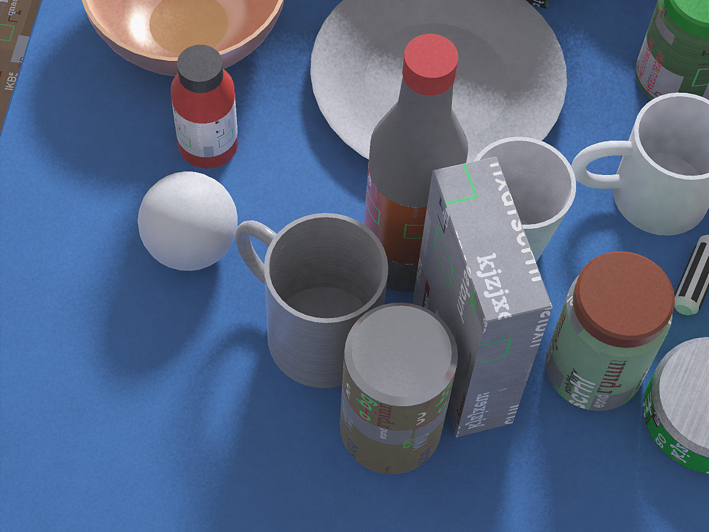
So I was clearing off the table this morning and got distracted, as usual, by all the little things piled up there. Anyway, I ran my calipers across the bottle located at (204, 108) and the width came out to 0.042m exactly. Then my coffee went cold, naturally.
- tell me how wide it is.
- 0.042m
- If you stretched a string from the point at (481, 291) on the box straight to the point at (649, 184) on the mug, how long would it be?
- Approximately 0.229m
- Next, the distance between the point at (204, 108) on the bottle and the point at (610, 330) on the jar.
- Approximately 0.312m
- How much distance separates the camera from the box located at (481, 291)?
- Approximately 0.807m
